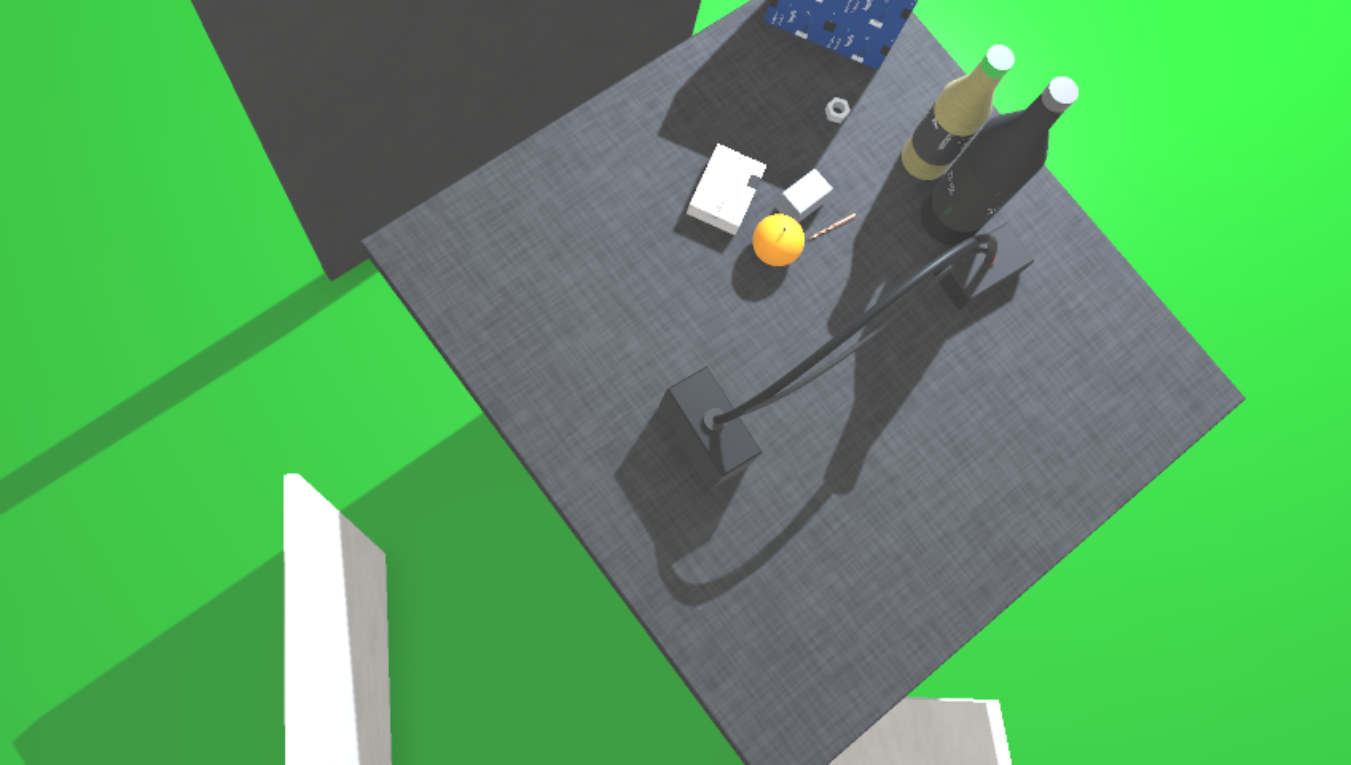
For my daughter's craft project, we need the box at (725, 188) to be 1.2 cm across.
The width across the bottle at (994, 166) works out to 7.3 cm.
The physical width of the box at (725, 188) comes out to 6 cm.
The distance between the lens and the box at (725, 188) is 129.4 cm.
